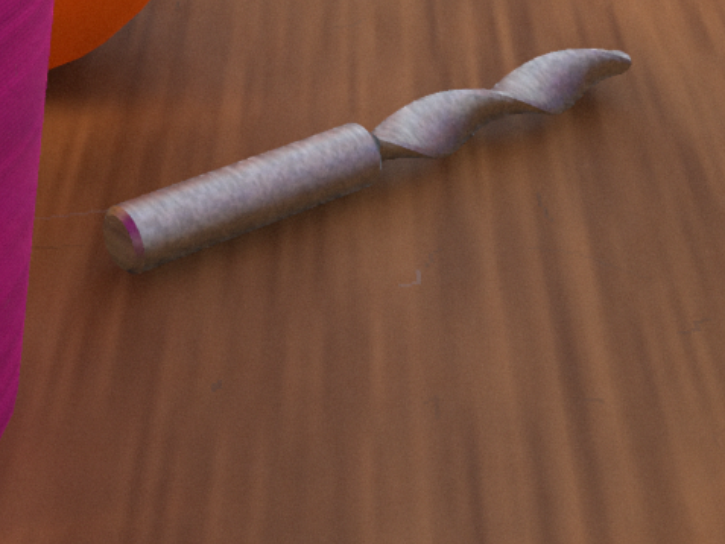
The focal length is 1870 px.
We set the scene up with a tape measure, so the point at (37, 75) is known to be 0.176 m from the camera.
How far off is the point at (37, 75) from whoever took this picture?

0.176 m

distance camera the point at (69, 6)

0.244 m

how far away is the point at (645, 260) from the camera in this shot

0.227 m

